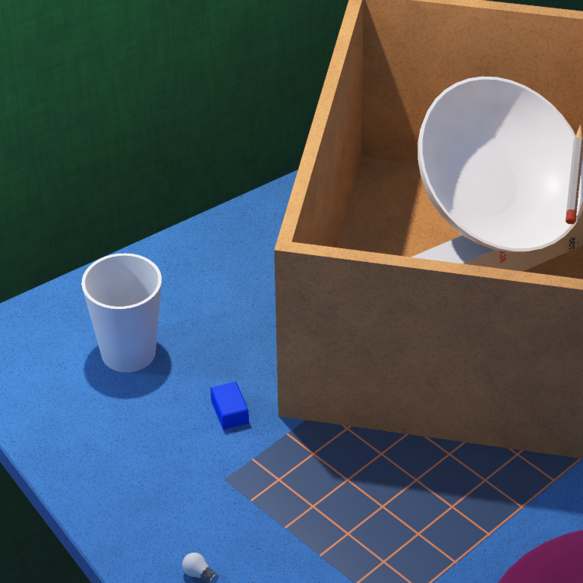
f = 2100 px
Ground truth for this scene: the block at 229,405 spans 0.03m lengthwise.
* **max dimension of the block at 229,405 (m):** 0.03
